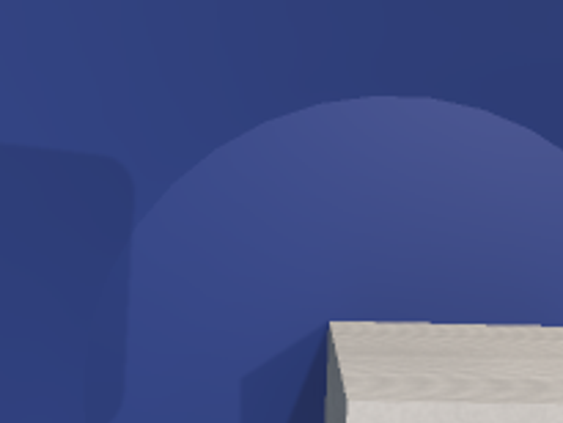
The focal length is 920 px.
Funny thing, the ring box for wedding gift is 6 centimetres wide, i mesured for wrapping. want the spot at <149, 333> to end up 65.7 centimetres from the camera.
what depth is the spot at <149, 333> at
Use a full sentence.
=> The distance from the camera to the spot at <149, 333> is 13.8 centimetres.
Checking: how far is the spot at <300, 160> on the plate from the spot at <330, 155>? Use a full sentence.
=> The segment joining the spot at <300, 160> on the plate and the spot at <330, 155> has a length of 0.4 centimetres.
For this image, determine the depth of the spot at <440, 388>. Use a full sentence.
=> The spot at <440, 388> sits 10.7 centimetres from the camera.
